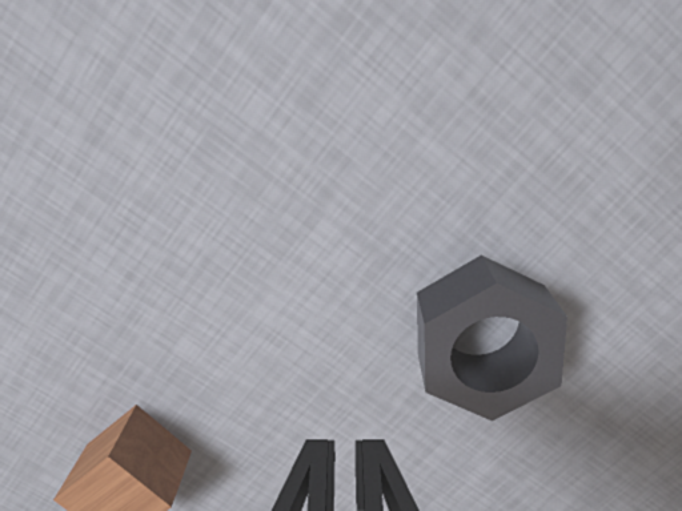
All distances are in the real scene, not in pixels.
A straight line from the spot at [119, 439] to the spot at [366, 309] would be 8.5 cm long.
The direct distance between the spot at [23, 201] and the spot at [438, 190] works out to 11.9 cm.
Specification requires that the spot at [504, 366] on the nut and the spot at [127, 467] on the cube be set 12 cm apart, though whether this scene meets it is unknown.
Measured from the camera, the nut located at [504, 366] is 18 cm away.
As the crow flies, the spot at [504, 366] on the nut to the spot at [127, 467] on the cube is 11.6 cm.
